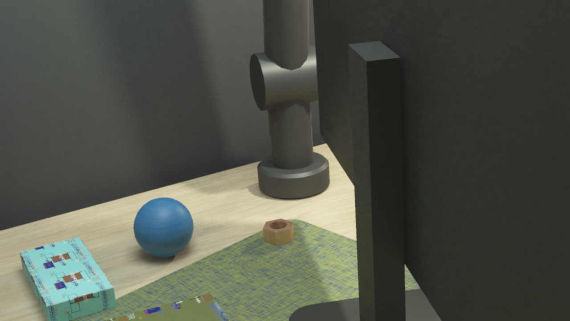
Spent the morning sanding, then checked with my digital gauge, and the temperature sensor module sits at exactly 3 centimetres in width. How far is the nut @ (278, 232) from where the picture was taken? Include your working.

Physical size ≈ 3.5 cm
Edges: (263, 233), (293, 230)
Size in the image = √((293 - 263)² + (233 - 230)²) = 30 px
Focal length ≈ 850 px
Distance from the camera = focal length × physical size / size in the image = 850 × 3.5 / 30 = 99.2 cm
